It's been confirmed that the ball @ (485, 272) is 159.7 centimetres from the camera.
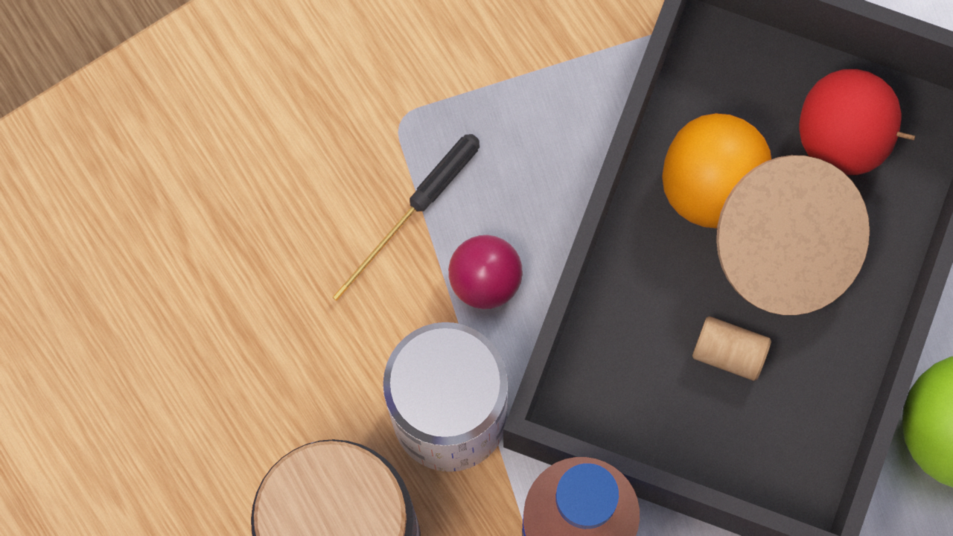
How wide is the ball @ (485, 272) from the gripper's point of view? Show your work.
Distance = 159.7 cm (your figure)
Edges: (448, 271), (522, 271)
Size in the image = 522 − 448 = 74 px
Focal length ≈ 2480 px
Real size = distance × size in the image ÷ focal length = 159.7 × 74 ÷ 2480 = 4.8 cm
